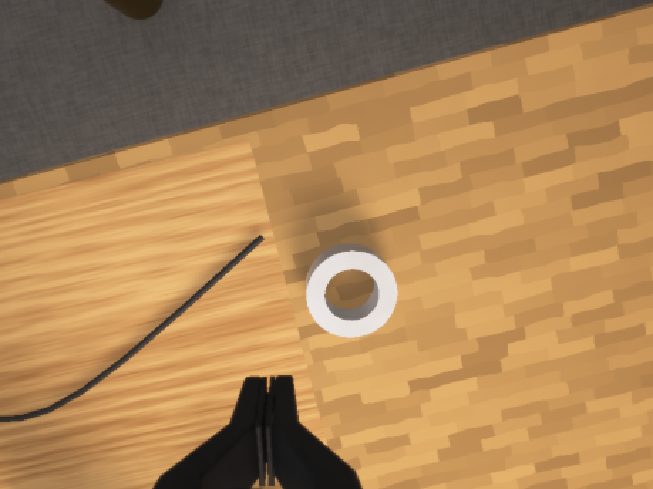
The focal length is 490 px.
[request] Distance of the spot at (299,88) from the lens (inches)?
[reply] 34.7 in
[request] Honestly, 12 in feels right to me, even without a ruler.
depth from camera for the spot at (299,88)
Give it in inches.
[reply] 34.7 in
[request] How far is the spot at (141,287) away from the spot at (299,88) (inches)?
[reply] 26.3 in
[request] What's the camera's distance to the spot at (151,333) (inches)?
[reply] 11.7 in
